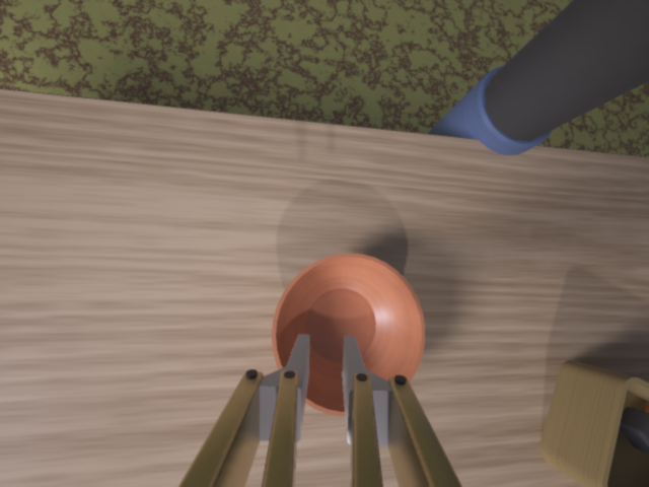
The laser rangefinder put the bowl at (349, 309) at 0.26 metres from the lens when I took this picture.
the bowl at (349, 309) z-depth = 0.26 metres.
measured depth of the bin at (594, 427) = 0.244 metres.
